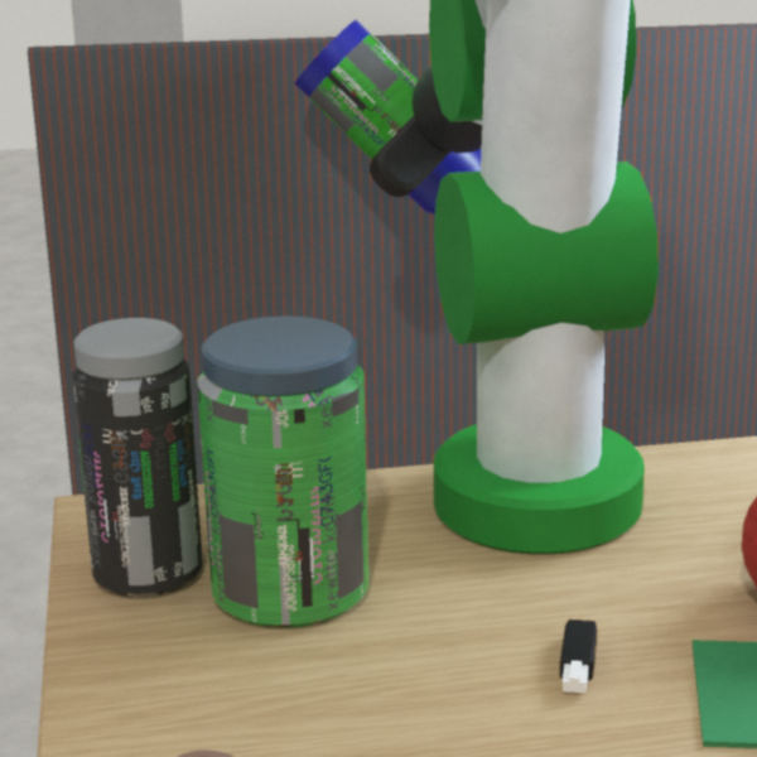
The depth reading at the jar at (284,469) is 831 mm.
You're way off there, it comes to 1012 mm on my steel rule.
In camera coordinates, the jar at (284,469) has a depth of 1012 mm.
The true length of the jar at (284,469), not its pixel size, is 199 mm.
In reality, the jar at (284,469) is 101 mm wide.
